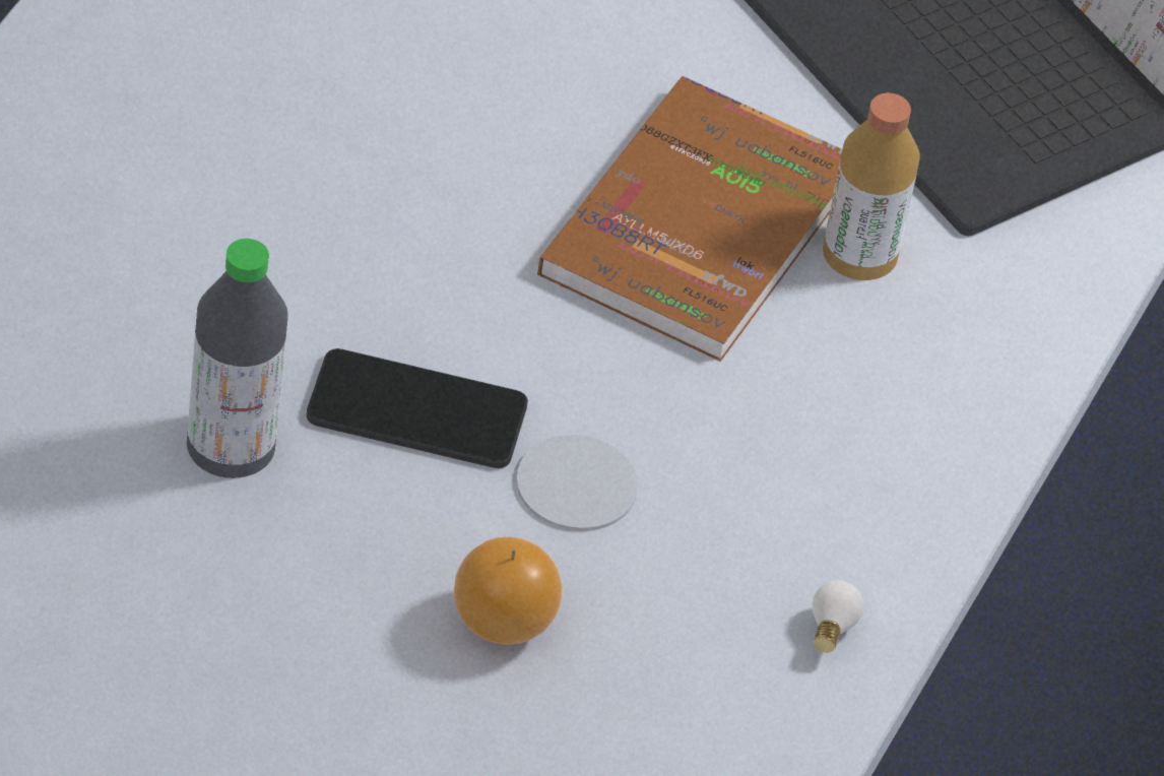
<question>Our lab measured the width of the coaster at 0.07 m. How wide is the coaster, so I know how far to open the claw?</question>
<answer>Using the given value, 0.07 m.</answer>
